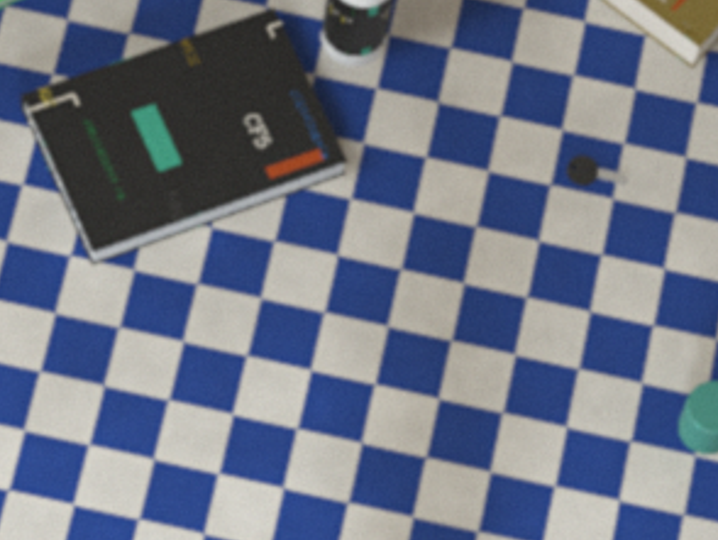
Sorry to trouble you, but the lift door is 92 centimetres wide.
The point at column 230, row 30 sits 293 centimetres from the camera.
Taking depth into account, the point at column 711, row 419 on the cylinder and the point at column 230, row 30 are 46 centimetres apart.
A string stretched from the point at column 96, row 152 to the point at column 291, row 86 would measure 15 centimetres.
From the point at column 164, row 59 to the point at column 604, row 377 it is 40 centimetres.
